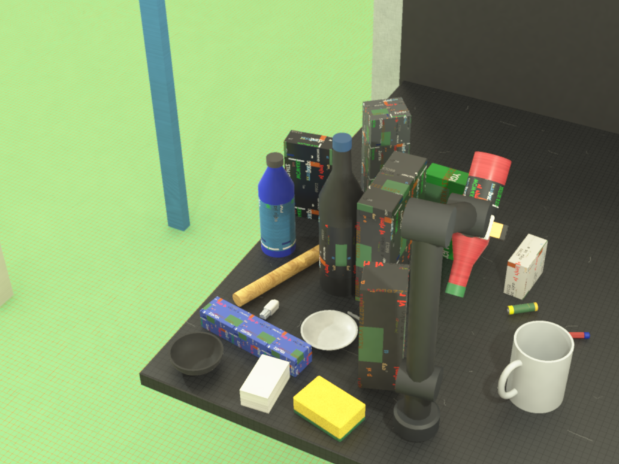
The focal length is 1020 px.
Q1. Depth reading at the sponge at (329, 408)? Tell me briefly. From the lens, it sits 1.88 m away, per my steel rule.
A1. 1.88 m.

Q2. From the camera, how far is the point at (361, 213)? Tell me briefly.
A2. The depth is 2.02 m.

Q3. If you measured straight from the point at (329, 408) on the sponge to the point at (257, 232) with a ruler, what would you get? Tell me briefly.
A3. 2.18 m

